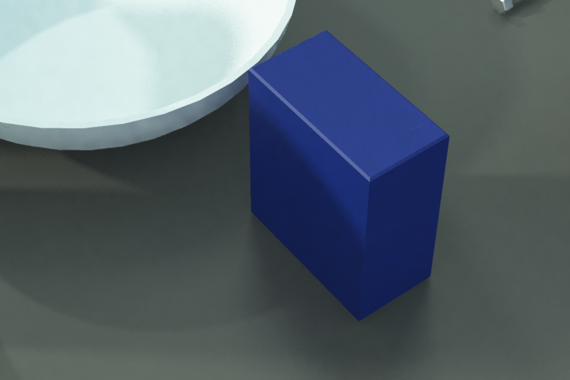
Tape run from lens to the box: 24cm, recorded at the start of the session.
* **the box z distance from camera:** 24cm.
